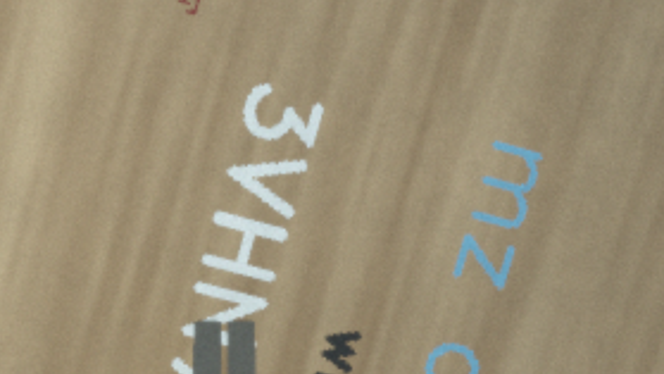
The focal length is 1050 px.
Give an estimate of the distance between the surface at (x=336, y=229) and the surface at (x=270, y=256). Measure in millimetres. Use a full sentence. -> The segment joining the surface at (x=336, y=229) and the surface at (x=270, y=256) has a length of 11mm.
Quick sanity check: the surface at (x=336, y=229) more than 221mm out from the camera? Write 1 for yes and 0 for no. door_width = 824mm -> 0
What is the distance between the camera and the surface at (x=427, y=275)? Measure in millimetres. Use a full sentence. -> The distance between the lens and the surface at (x=427, y=275) is 164mm.
